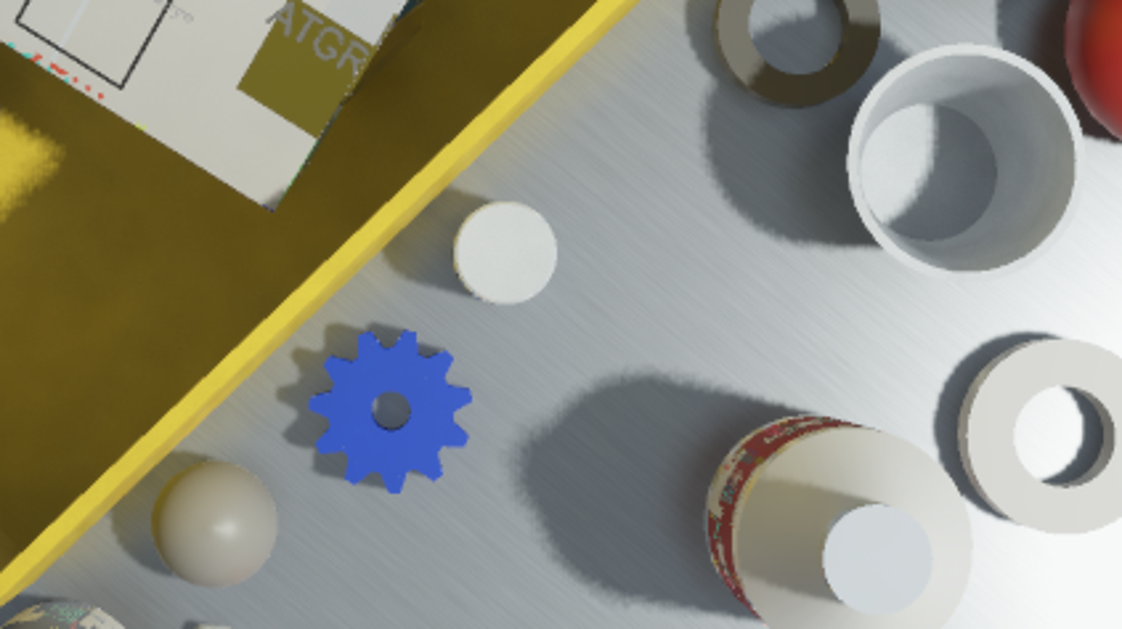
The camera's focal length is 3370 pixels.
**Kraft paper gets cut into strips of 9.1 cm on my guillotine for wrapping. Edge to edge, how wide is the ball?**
about 3.9 cm

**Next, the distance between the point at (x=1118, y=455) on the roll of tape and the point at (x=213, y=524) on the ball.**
about 28.5 cm

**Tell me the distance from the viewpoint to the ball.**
about 104 cm

